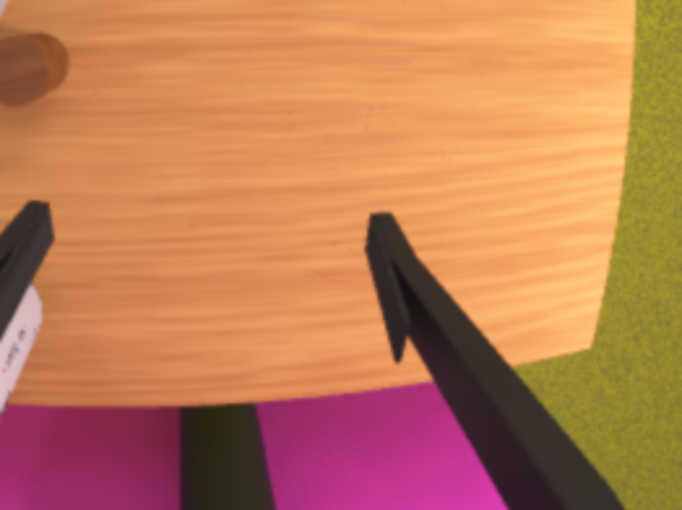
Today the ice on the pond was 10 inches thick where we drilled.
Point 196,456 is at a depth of 21.4 inches.
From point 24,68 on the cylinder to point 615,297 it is 71.2 inches.
